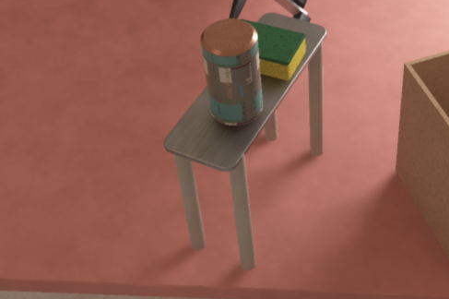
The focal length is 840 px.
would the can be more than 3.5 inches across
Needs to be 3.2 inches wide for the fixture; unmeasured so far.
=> no
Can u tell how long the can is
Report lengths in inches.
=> 5.2
